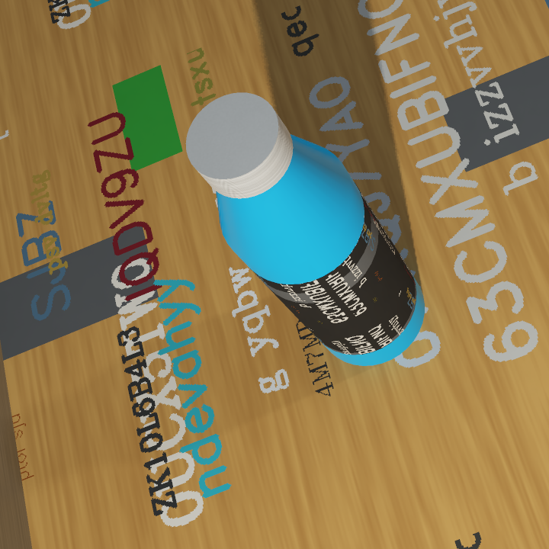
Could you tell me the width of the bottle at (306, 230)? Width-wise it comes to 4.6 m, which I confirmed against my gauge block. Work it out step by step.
4.6 m can't be right, so I'll go by the picture.
Distance from the camera ≈ 37.6 cm
Edges: (256, 274), (354, 182)
Span in pixels = √((354 − 256)² + (274 − 182)²) = 134 px
Focal length ≈ 1110 px
Actual span = distance from the camera × span in pixels ÷ focal length = 37.6 × 134 ÷ 1110 = 4.5 cm
